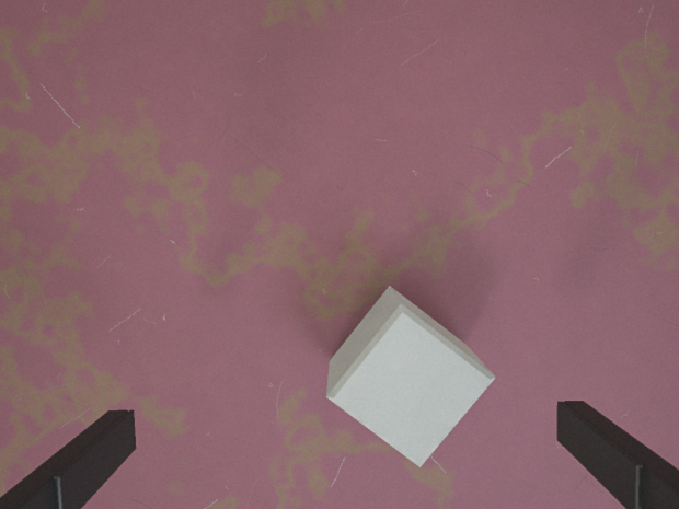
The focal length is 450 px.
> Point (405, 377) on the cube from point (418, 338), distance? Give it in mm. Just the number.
11
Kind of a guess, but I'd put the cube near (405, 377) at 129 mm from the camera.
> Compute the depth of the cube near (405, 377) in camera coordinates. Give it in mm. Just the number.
118
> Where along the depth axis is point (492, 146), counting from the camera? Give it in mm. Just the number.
144
